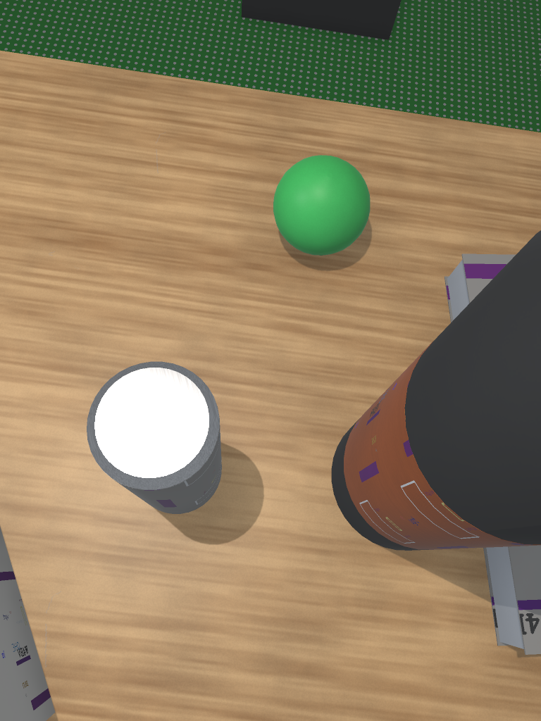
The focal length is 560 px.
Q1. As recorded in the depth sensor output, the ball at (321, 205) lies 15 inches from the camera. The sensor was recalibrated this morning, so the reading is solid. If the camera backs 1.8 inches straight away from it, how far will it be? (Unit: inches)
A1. 16.8 inches.

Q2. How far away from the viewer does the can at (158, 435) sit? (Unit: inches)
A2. 9.4 inches.

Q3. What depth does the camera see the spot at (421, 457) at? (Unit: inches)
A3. 8.4 inches.

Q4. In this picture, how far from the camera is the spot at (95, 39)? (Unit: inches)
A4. 64.7 inches.

